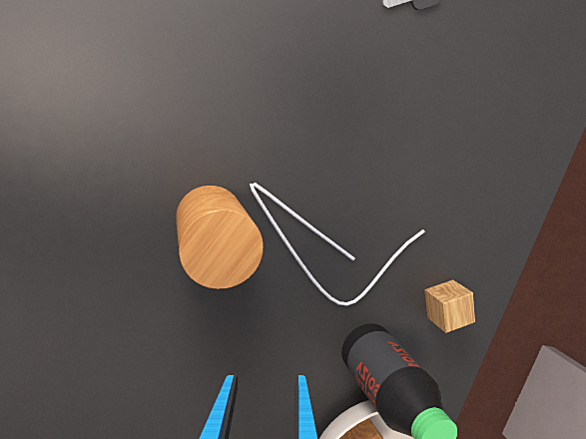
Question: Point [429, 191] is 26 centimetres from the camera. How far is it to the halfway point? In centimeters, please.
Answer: That comes to 13 centimetres.

